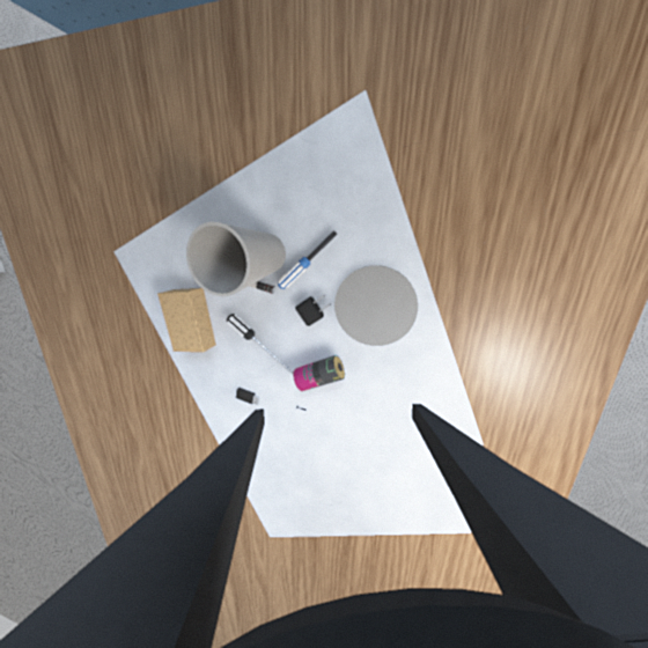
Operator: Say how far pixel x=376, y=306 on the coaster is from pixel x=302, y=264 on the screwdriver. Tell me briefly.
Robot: Straight line: 10.1 cm.
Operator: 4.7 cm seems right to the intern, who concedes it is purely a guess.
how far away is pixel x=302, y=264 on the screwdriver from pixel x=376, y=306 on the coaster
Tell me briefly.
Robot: Estimated: 10.1 cm.
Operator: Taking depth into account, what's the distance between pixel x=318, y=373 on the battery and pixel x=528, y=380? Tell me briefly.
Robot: The distance is about 24 cm.
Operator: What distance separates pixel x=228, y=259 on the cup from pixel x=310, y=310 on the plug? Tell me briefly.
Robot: roughly 11.1 cm
